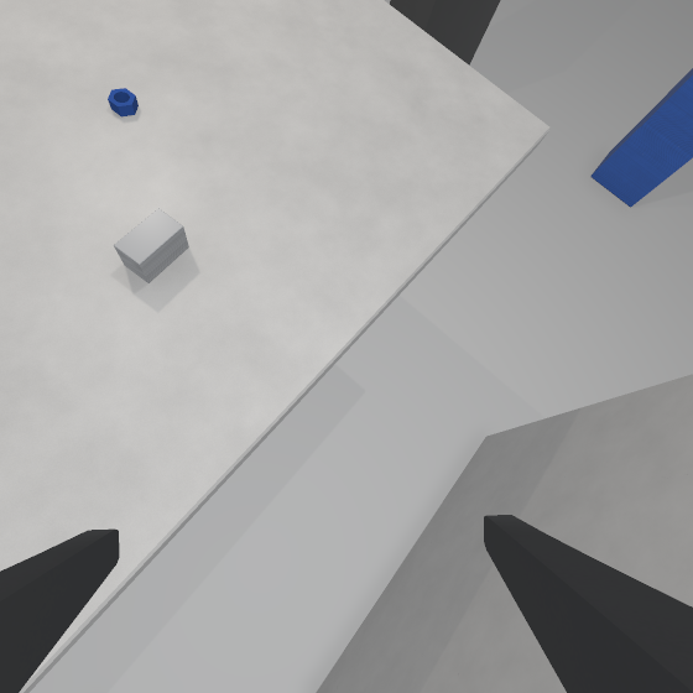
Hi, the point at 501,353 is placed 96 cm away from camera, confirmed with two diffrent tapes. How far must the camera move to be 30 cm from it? 66 cm.
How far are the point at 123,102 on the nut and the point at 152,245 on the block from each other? 13.5 cm.
